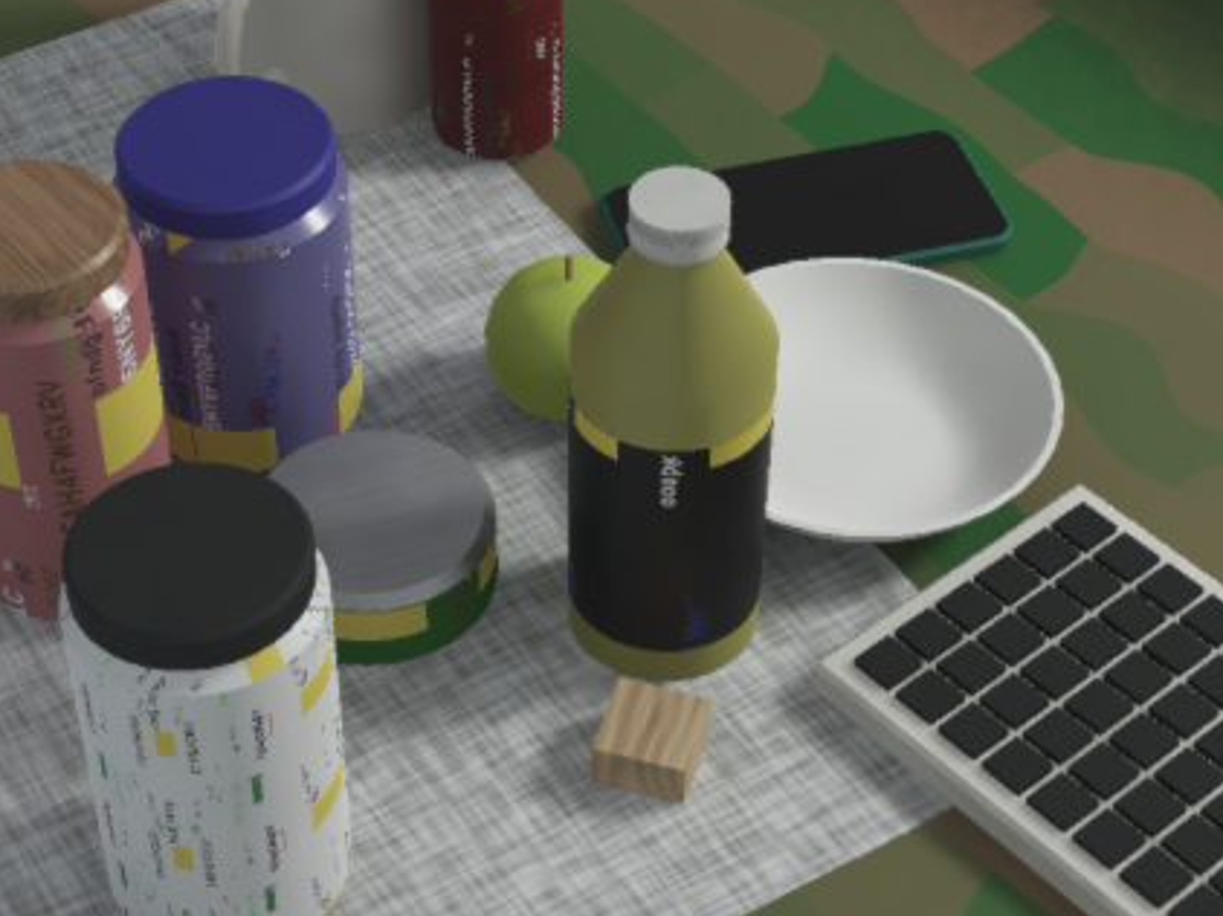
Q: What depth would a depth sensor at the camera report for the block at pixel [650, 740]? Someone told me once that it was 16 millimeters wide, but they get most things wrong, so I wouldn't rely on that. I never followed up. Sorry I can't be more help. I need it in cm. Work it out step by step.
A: Actual size: about 3.3 cm
Edges: (600, 728), (701, 753)
Size in pixels = sqrt((701 - 600)^2 + (753 - 728)^2) = 104 px
Focal length: about 2760 px
Depth = focal length * actual size / size in pixels = 2760 * 3.3 / 104 = 87.6 cm
